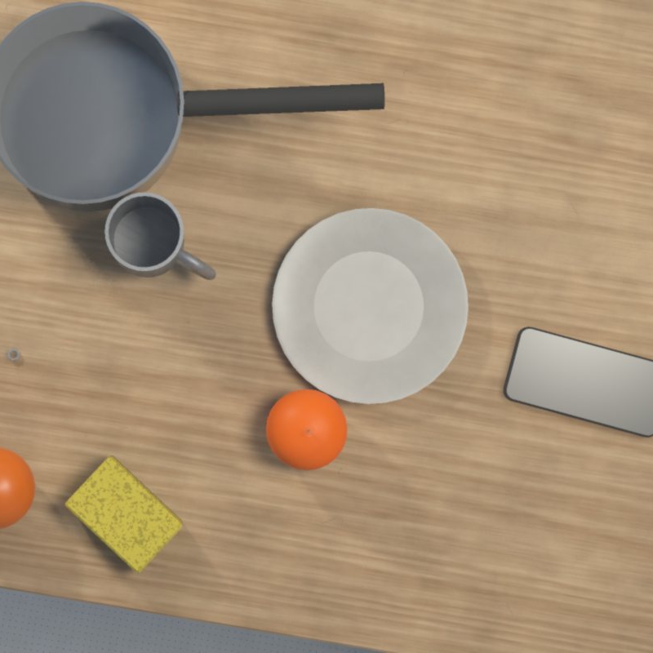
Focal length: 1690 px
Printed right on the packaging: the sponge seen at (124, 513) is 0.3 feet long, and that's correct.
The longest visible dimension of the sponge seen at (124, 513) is 0.3 feet.
